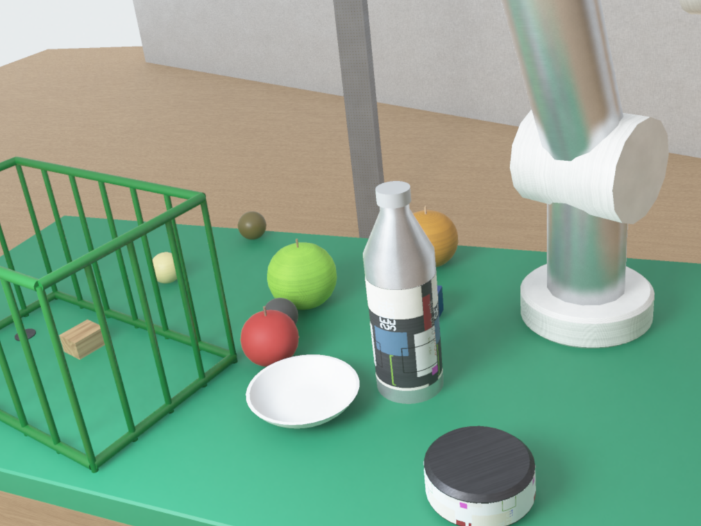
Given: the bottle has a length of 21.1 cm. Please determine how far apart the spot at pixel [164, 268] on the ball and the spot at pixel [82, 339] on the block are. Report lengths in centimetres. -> 15.6 centimetres.
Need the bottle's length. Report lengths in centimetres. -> 21.1 centimetres.
